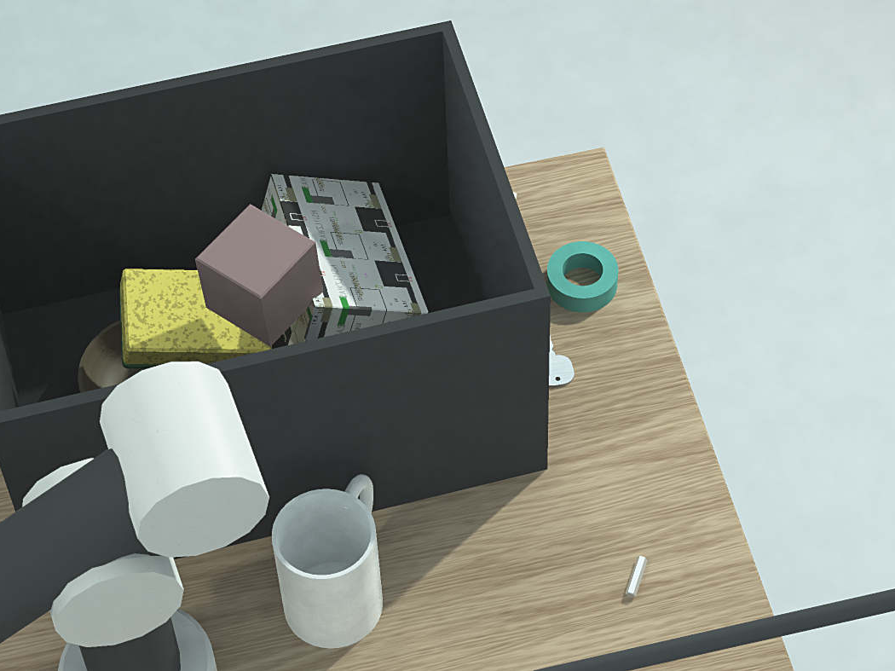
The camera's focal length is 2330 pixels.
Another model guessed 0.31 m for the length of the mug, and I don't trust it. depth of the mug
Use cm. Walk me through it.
Physical span ≈ 11.7 cm
Edge pixels: (320, 490), (334, 647)
Span in the image = √((334 - 320)² + (647 - 490)²) = 158 px
Distance = focal length · physical span / span in the image = 2330 · 11.7 / 158 = 172.5 cm
